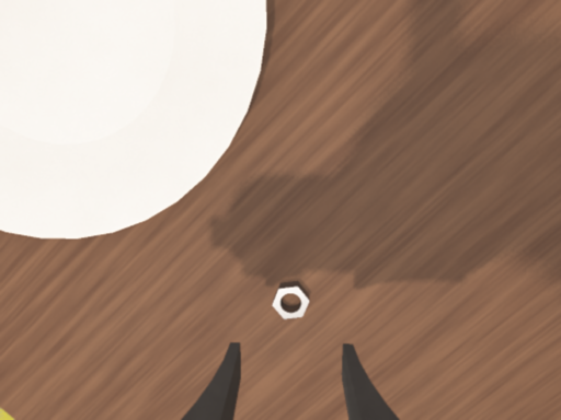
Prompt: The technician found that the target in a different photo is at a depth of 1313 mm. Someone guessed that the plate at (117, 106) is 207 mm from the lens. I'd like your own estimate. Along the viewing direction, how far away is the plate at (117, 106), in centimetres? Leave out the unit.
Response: 20.8

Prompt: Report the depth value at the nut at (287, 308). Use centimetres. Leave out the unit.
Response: 22.5

